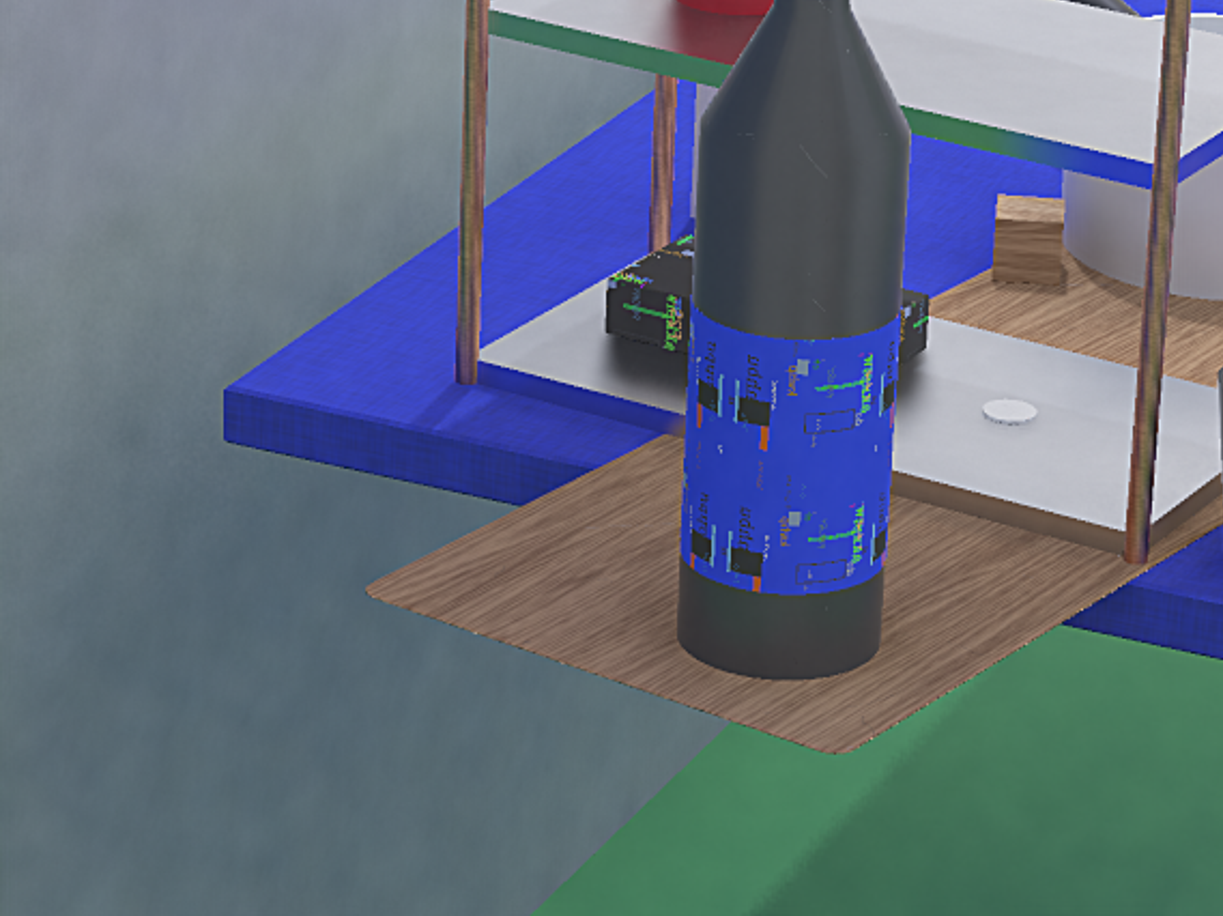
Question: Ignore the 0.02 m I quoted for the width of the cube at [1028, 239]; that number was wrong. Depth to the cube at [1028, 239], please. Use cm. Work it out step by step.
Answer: Actual size ≈ 3.2 cm
Endpoints: (996, 237), (1060, 242)
Size in the image = √((1060 - 996)² + (242 - 237)²) = 64 px
Focal length ≈ 5610 px
Depth = focal length × actual size / size in the image = 5610 × 3.2 / 64 = 280.5 cm
